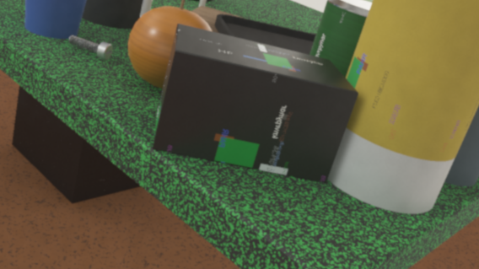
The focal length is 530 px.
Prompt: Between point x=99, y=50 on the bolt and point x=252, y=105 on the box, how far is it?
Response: 19.6cm

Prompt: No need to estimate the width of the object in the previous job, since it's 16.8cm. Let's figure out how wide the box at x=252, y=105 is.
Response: 12cm

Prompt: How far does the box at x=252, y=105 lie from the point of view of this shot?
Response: 33.5cm

